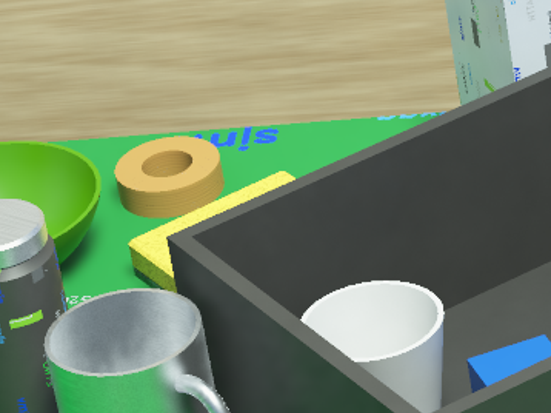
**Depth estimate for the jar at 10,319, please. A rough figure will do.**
2.3 m

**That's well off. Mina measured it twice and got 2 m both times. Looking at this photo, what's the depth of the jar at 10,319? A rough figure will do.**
2 m

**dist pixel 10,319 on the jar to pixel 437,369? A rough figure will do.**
0.2 m

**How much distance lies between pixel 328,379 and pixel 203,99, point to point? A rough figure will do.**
0.7 m

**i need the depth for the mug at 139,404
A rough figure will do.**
2 m

